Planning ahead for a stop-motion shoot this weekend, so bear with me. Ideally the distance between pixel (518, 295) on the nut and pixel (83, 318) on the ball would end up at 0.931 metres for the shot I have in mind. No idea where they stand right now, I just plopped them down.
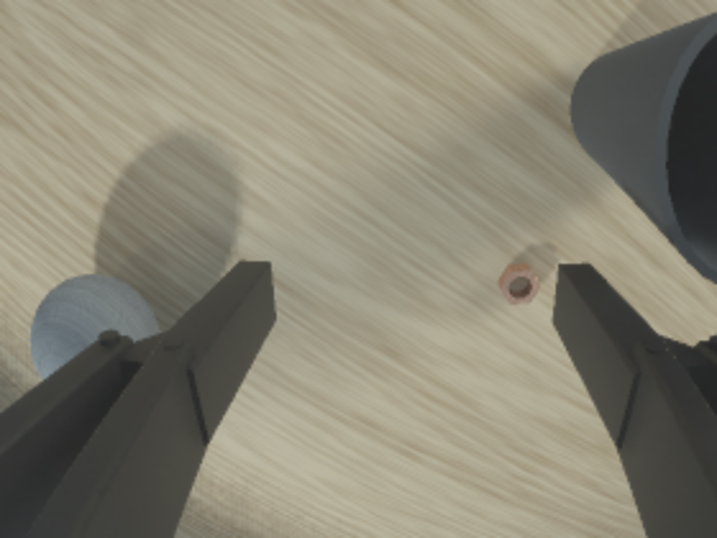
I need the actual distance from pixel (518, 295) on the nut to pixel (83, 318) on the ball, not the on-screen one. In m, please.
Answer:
0.191 metres
